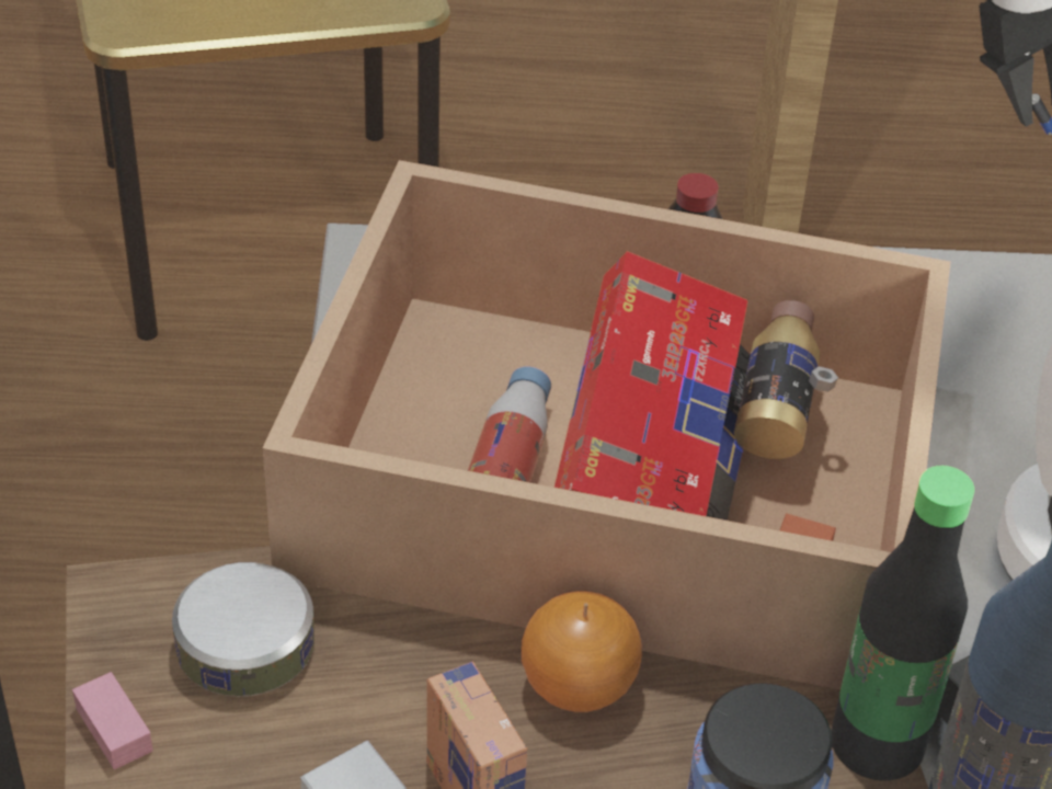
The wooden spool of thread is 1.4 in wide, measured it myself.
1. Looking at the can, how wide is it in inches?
It measures about 3.3 in.
